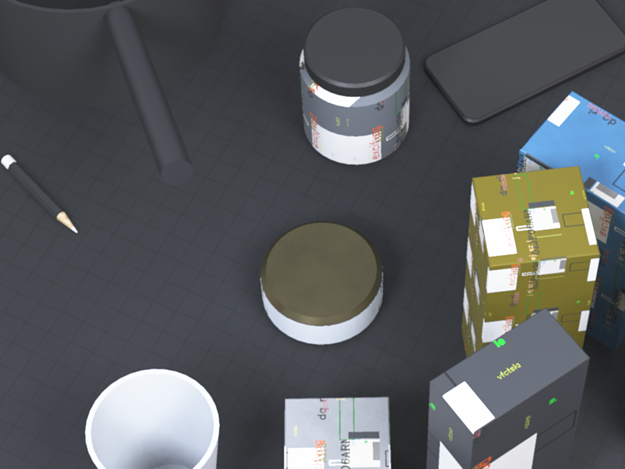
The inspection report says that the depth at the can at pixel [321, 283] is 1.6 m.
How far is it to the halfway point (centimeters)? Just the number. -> 80
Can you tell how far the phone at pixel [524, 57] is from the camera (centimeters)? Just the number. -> 176.9
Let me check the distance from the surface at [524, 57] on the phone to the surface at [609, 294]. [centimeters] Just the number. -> 32.5
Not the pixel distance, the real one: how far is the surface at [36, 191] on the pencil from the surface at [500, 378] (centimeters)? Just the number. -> 57
